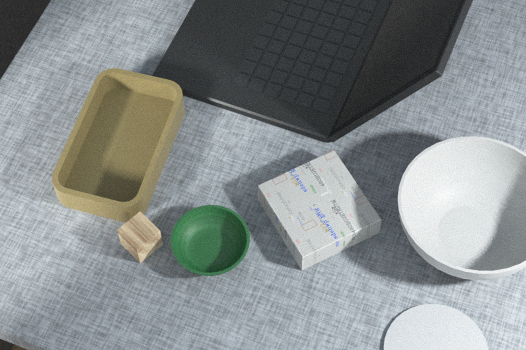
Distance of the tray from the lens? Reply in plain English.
The distance between the lens and the tray is 117.9 cm.
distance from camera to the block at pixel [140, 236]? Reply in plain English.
The camera sees the block at pixel [140, 236] at a depth of 108.7 cm.
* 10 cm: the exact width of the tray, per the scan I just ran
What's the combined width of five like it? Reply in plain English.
That comes to 50 cm.
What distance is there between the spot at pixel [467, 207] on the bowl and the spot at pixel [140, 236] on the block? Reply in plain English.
As the crow flies, the spot at pixel [467, 207] on the bowl to the spot at pixel [140, 236] on the block is 31.8 cm.
